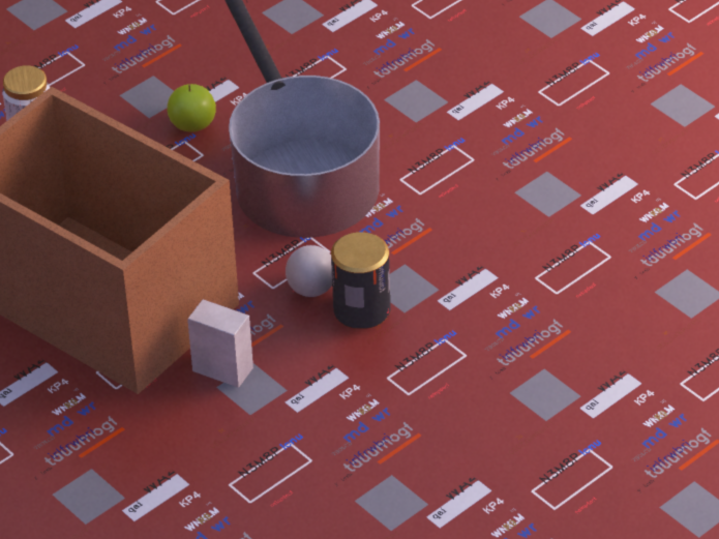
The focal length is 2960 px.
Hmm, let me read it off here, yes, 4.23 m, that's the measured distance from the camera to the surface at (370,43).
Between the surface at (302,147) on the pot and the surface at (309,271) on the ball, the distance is 0.3 m.
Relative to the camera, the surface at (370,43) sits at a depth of 4.23 m.
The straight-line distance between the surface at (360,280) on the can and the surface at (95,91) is 0.62 m.
